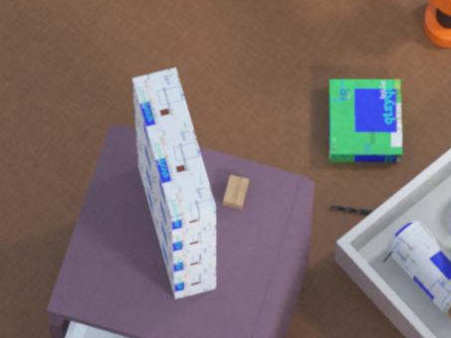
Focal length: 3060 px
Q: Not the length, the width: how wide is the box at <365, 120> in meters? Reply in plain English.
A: Measured across, the box at <365, 120> comes to 0.1 m.
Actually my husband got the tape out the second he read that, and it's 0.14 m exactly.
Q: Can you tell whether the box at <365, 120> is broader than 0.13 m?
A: Yes
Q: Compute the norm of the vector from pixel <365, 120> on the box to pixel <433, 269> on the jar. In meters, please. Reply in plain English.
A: Going straight from pixel <365, 120> on the box to pixel <433, 269> on the jar covers 0.35 m.
